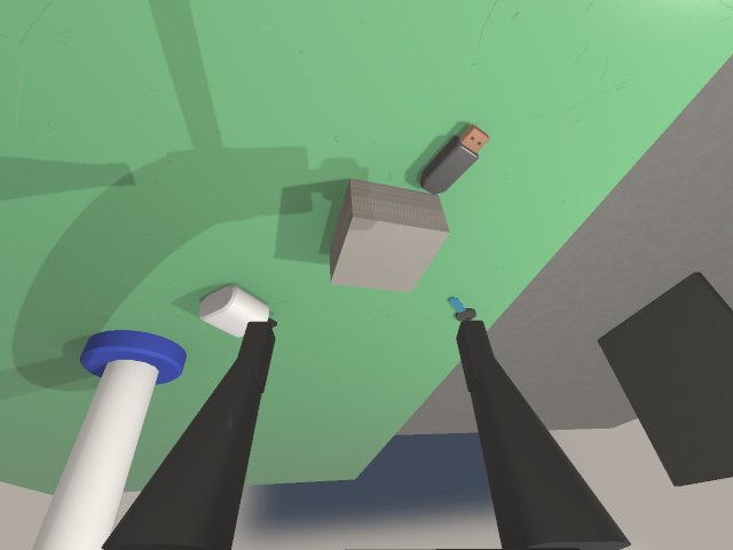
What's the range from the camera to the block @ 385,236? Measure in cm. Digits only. 20.6
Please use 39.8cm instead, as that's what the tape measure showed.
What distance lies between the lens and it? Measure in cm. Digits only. 39.8
